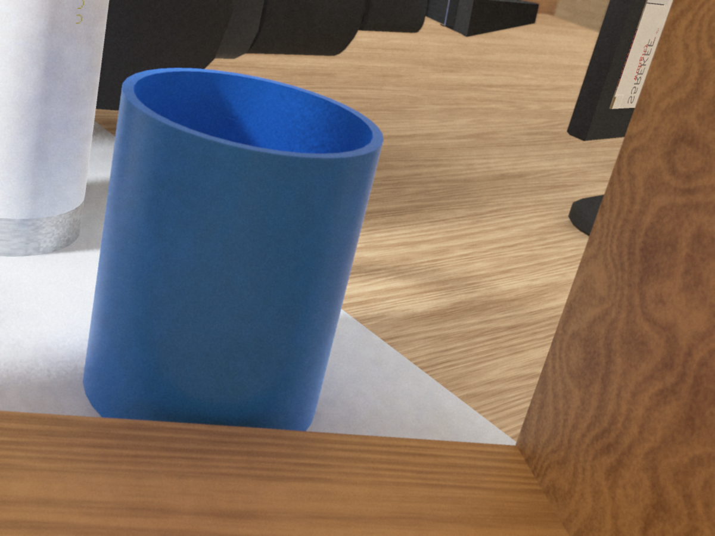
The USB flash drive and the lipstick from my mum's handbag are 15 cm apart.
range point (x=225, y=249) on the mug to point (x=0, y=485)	7.6 cm
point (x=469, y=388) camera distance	34.1 cm
